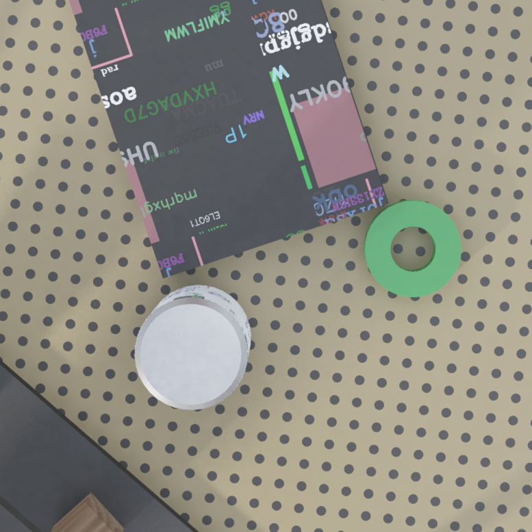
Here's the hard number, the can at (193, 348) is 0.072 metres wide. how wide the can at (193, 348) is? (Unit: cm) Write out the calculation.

Actual size ~ 7.2 cm, as given
No estimate is needed, so the answer is 7.2 cm.
